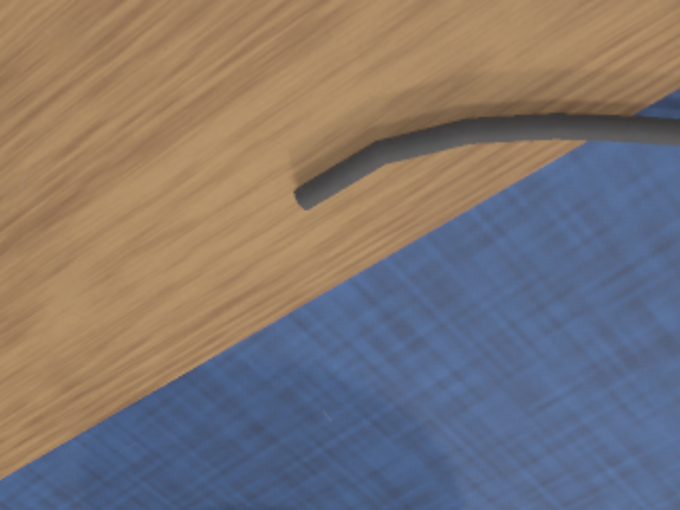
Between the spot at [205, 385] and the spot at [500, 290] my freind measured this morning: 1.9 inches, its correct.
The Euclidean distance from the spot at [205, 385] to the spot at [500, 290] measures 1.9 inches.
